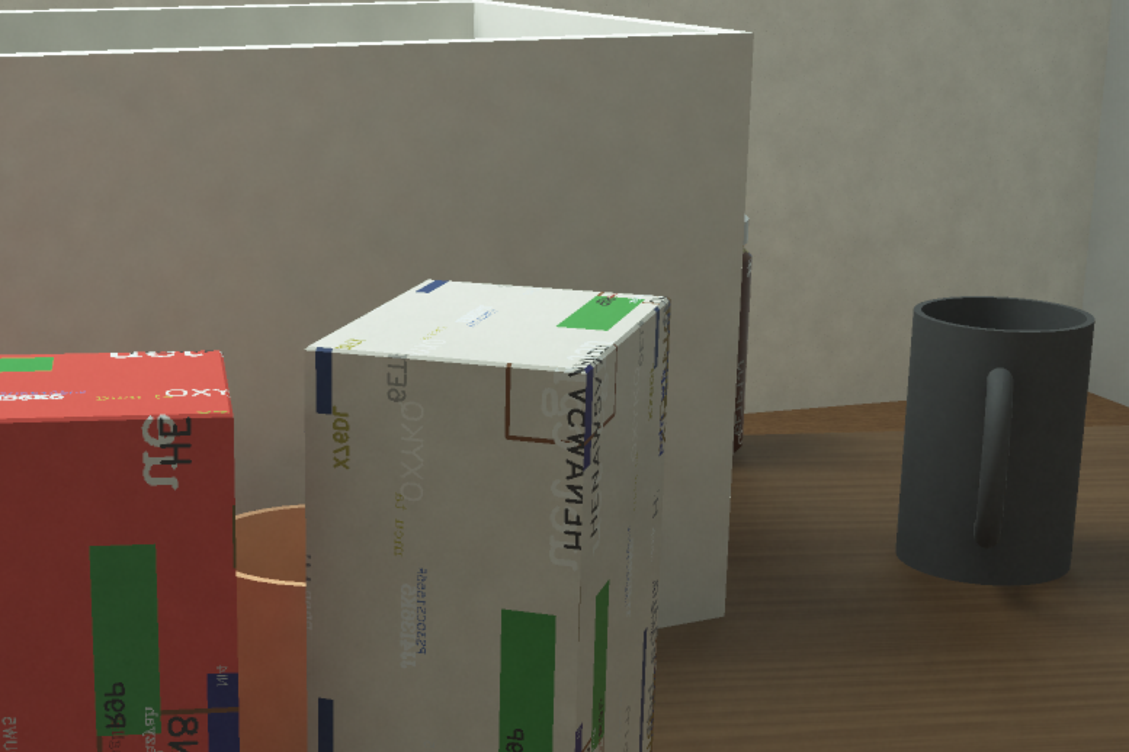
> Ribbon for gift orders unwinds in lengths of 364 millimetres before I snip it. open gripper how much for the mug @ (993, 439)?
Roughly 70 millimetres
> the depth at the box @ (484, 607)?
Roughly 470 millimetres
